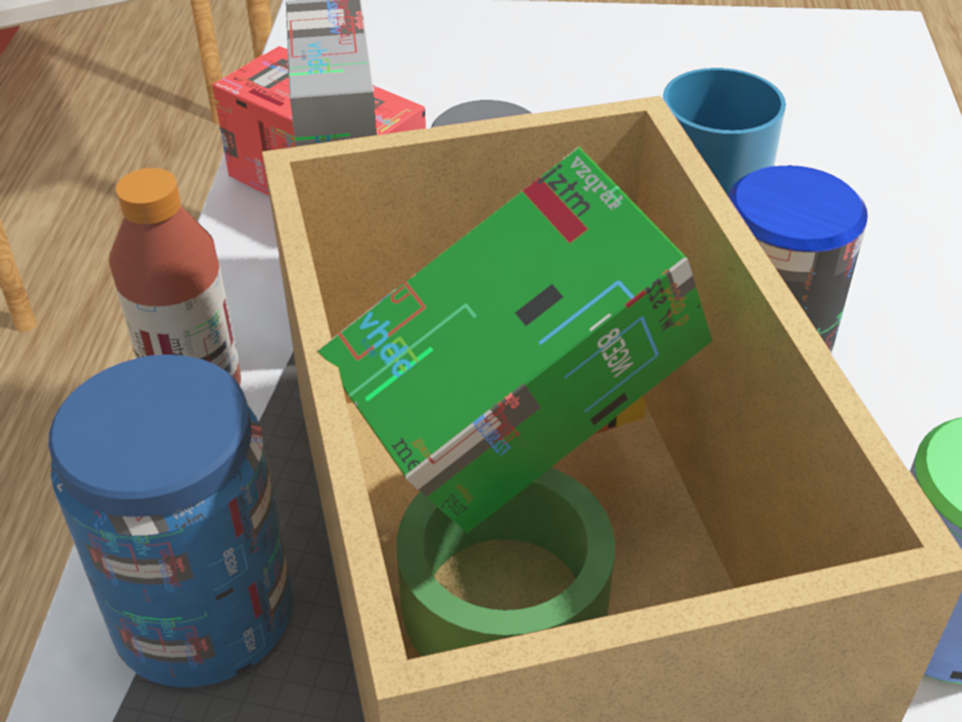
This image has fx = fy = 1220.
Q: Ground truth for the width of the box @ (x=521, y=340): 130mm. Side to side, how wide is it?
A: 130mm
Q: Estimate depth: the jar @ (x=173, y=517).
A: around 479mm
